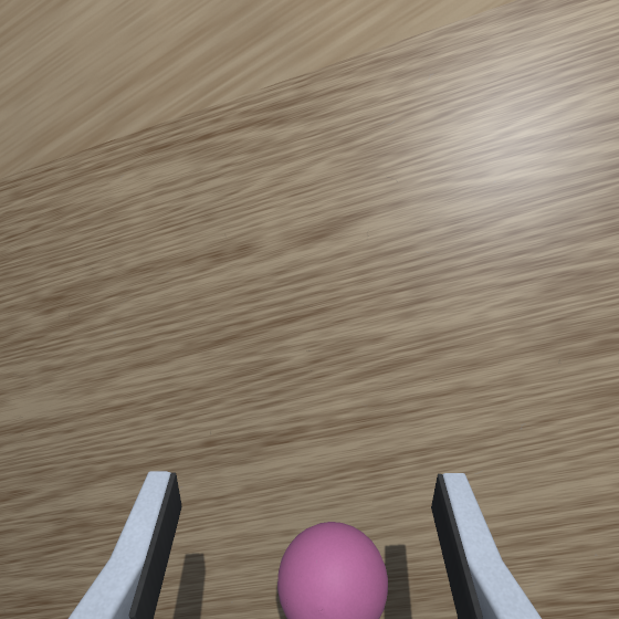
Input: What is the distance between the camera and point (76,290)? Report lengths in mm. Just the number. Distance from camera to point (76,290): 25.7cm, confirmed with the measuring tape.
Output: 257
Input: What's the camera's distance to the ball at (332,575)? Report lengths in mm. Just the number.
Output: 182
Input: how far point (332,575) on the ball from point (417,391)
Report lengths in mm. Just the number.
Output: 79
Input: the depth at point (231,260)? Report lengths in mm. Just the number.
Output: 240
